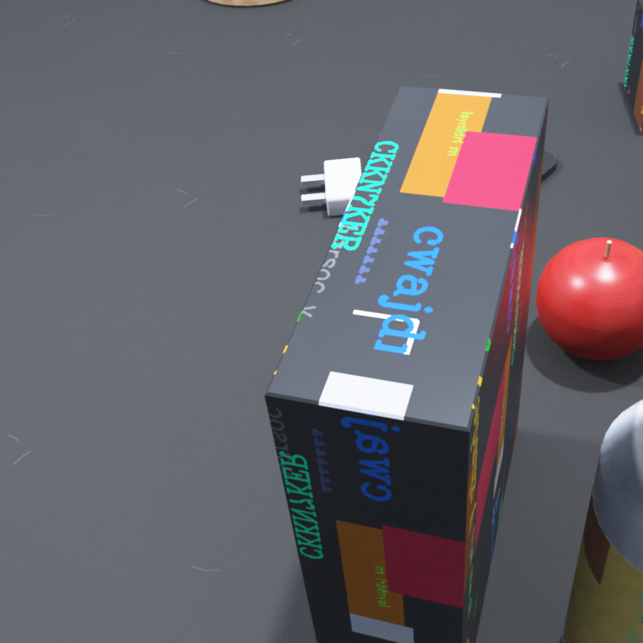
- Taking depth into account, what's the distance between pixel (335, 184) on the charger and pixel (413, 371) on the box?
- roughly 395 mm
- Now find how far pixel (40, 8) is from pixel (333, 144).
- roughly 400 mm
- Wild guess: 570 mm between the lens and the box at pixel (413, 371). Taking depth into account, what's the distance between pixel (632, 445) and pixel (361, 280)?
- roughly 103 mm
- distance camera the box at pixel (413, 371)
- roughly 263 mm
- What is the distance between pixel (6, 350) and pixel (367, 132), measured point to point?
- roughly 316 mm
